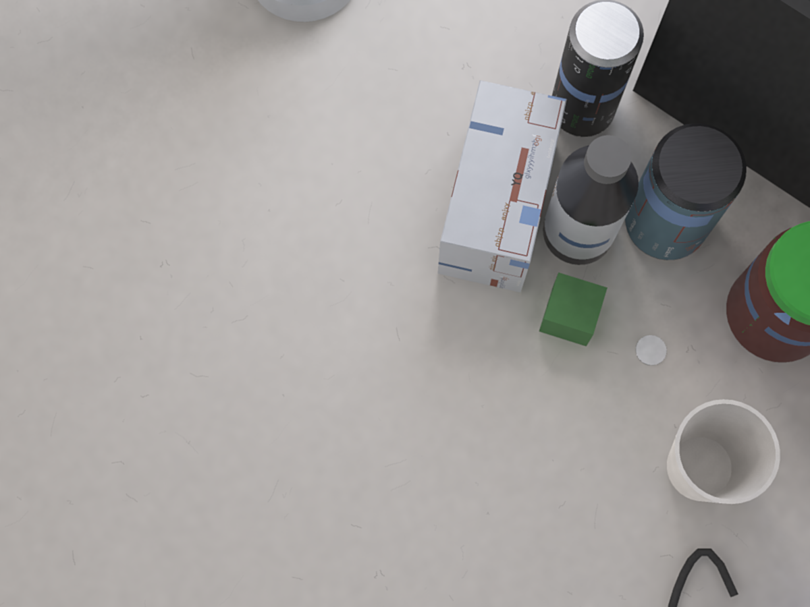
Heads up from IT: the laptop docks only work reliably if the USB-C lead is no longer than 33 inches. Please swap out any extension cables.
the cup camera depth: 36.5 inches
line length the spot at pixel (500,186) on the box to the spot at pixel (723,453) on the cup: 10.3 inches
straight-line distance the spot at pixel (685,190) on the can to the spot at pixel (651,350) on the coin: 5.8 inches
